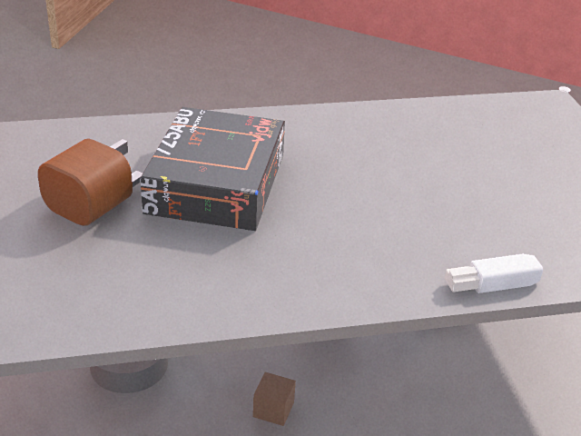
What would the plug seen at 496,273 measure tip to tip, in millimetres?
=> 54
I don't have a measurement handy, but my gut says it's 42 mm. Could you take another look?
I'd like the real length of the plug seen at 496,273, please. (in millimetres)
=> 54
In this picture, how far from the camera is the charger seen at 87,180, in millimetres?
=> 487
